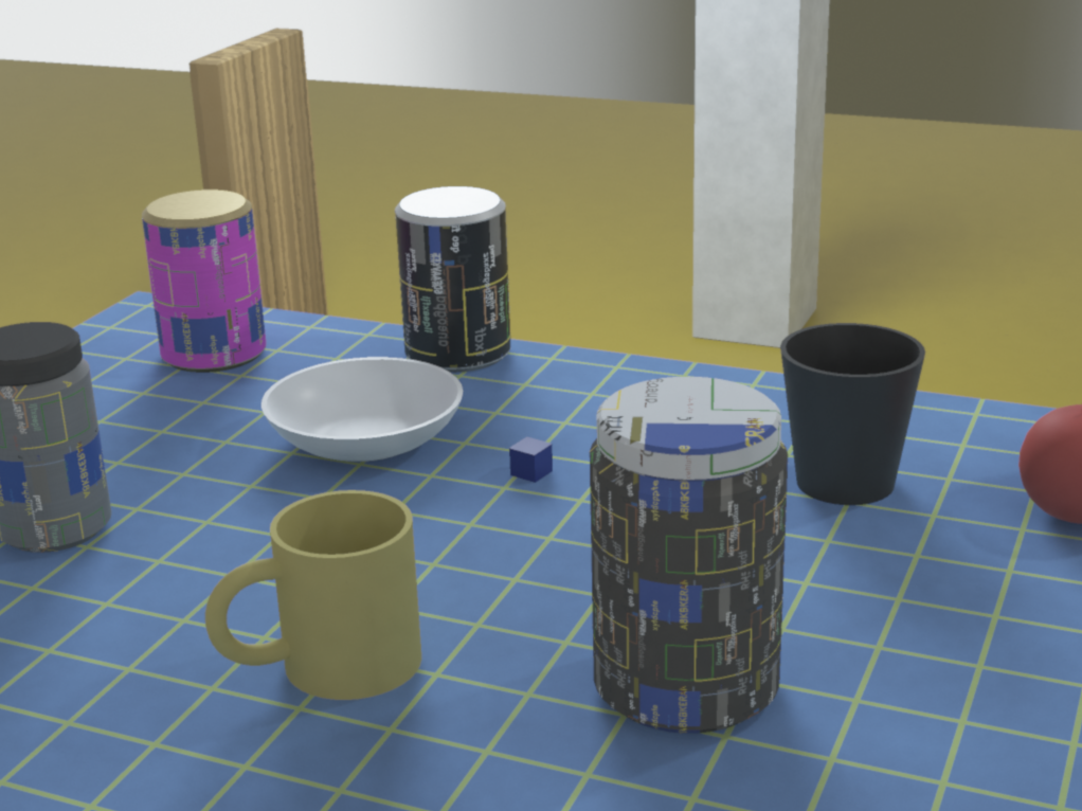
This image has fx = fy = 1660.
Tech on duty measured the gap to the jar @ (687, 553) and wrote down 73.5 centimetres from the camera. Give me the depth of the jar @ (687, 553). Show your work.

Distance: about 73.5 cm (from the question)
Answer: 73.5 cm
